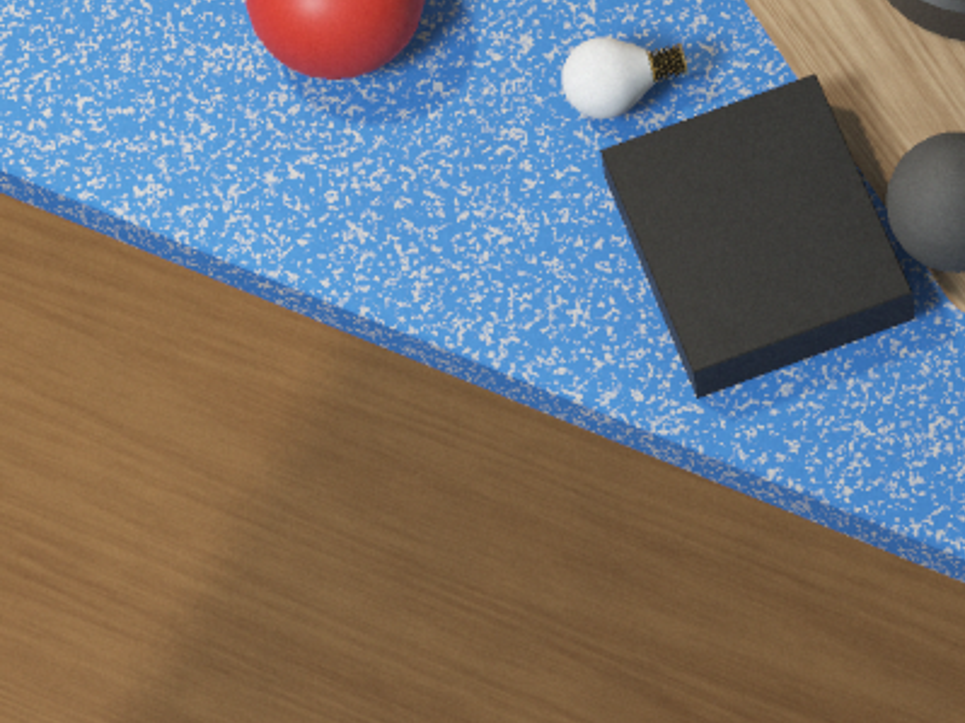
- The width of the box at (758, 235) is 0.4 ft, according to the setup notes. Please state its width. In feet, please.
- 0.4 ft
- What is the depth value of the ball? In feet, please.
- 9.7 ft
